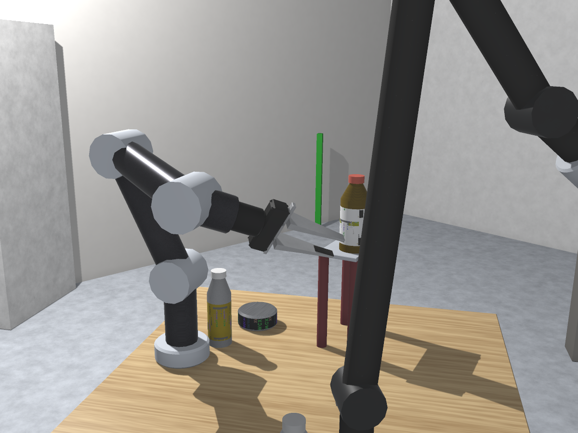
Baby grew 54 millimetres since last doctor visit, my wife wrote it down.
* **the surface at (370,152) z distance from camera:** 4769 millimetres
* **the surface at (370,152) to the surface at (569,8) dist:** 1724 millimetres
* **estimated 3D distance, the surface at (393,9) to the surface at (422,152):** 4089 millimetres
